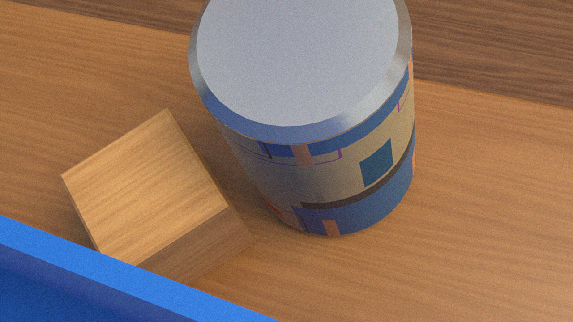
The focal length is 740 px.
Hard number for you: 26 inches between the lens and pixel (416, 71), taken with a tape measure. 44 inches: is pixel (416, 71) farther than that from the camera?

No.

